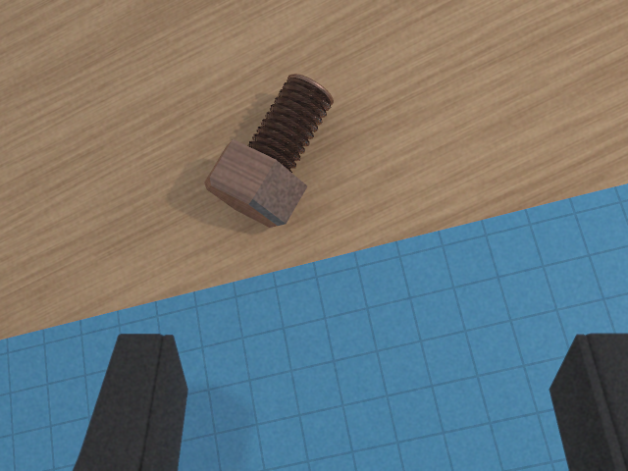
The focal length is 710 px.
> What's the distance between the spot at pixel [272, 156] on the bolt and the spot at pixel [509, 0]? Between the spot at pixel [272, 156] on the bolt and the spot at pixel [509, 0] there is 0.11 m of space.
Straight line: 0.11 m.
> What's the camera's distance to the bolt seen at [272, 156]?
It's 0.246 m away.
